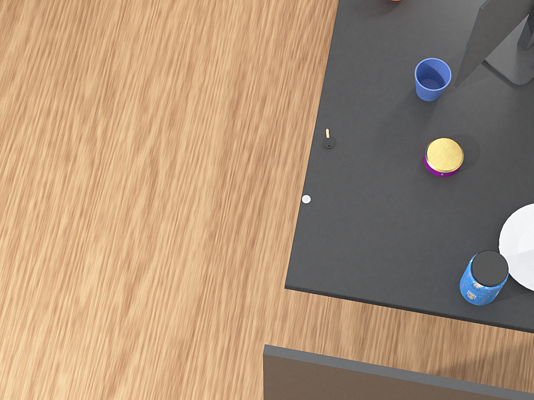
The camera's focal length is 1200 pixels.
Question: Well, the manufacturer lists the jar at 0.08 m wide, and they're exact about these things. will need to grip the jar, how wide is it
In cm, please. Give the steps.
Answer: Real span = 8.0 cm (your figure)
So the width is 8.0 cm.
